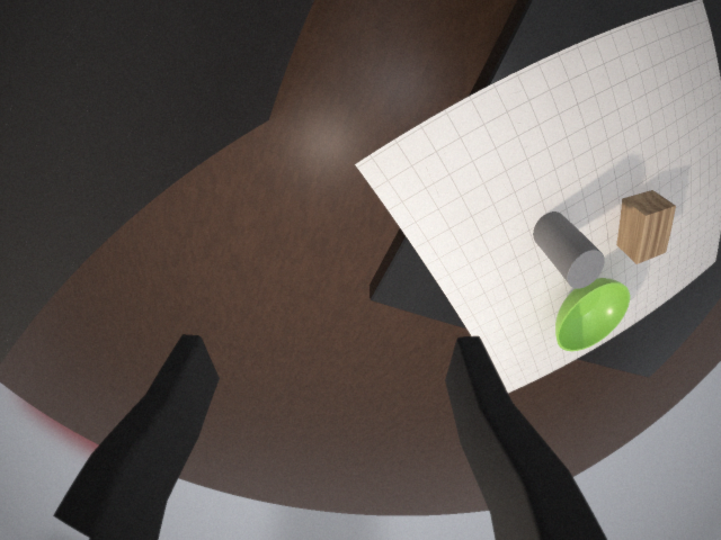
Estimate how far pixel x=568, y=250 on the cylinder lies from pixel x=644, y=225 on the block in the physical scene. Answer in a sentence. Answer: Pixel x=644, y=225 on the block and pixel x=568, y=250 on the cylinder are 4.4 inches apart.
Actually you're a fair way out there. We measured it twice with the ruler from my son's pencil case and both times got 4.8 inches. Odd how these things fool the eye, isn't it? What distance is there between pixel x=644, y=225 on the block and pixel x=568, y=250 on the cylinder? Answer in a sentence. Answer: Between pixel x=644, y=225 on the block and pixel x=568, y=250 on the cylinder, the distance is 4.8 inches.
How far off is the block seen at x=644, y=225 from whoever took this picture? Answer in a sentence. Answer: Measured from the camera, the block seen at x=644, y=225 is 9.3 inches away.
